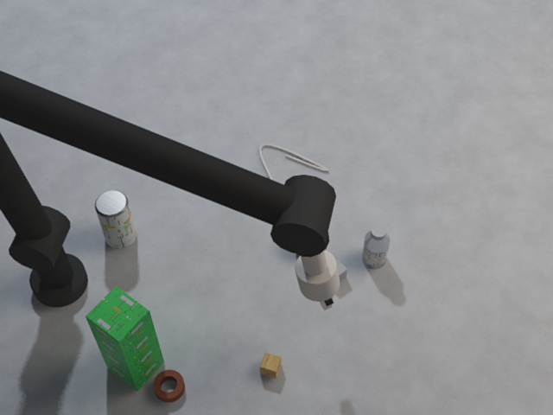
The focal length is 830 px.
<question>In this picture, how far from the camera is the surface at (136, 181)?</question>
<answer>1813 mm</answer>
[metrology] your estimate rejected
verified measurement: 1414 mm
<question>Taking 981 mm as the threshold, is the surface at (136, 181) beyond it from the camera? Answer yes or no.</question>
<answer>Yes</answer>
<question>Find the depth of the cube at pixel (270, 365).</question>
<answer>1192 mm</answer>
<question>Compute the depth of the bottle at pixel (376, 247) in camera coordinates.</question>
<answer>1262 mm</answer>
